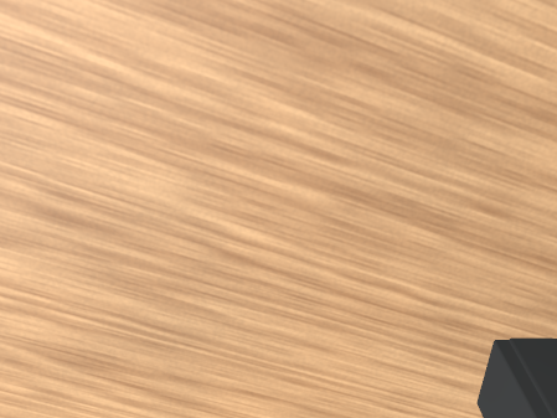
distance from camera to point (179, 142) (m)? about 0.11 m
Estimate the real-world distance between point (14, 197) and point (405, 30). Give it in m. about 0.071 m
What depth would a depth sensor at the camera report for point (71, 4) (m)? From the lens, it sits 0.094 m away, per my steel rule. 0.094 m
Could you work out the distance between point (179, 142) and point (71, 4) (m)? about 0.026 m
